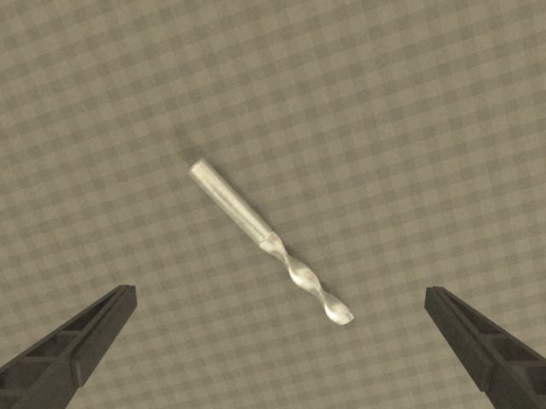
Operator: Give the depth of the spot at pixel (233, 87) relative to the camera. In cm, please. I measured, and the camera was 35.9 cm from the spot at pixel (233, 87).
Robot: 35.9 cm
